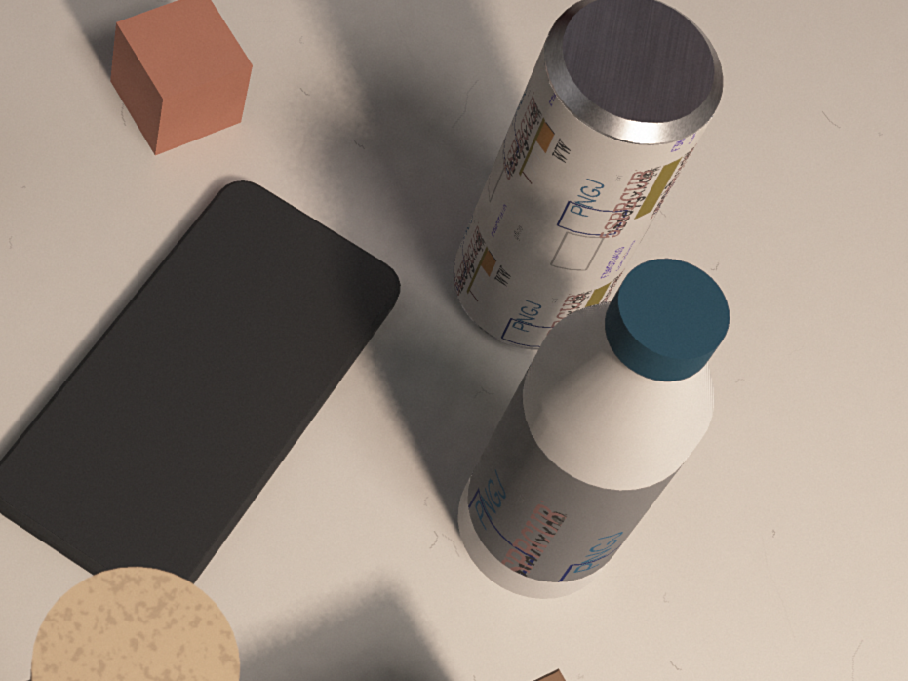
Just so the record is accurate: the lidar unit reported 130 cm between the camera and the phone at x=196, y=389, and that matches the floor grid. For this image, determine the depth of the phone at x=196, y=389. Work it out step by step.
Distance ≈ 130.0 cm (given)
There's nothing to calculate: the depth is 130.0 cm.
